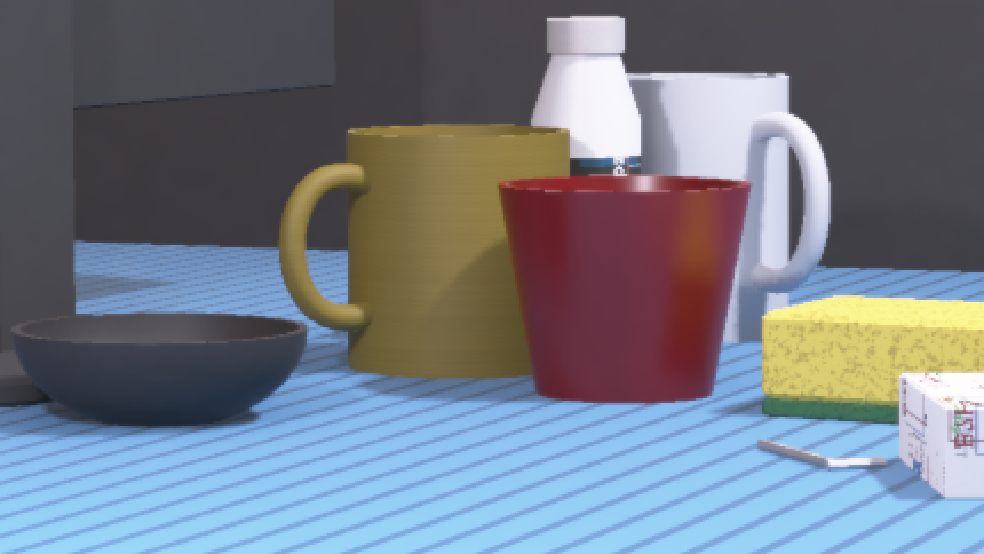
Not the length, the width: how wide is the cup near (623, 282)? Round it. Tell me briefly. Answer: 7 cm, roughly.
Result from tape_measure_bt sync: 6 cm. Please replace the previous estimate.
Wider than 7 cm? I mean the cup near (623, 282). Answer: no
